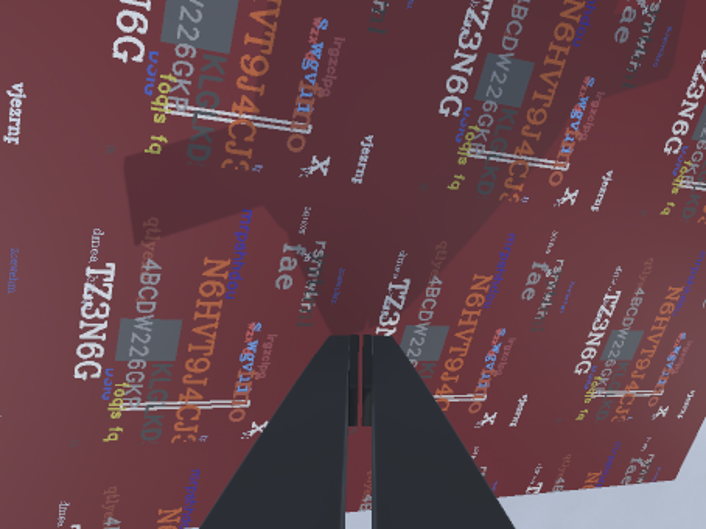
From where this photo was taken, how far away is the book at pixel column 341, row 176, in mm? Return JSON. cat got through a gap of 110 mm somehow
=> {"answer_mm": 164}
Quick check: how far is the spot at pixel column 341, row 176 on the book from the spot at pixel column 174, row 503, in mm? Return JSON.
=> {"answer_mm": 96}
